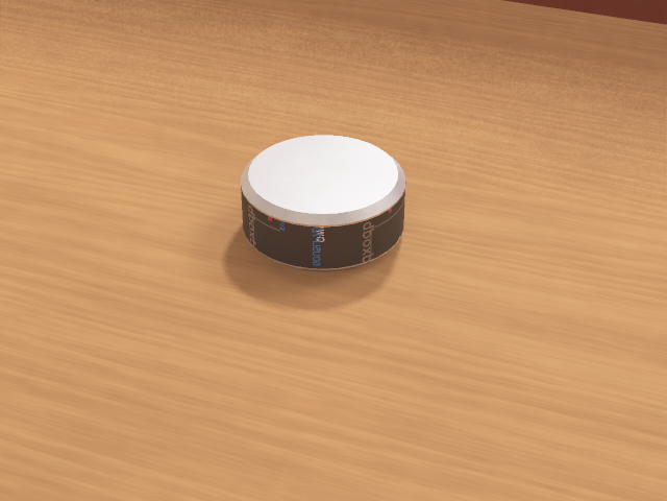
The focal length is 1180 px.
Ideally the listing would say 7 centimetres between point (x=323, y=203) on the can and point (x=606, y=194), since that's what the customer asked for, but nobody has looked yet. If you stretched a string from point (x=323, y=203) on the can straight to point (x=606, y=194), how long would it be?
Approx. 17.2 centimetres
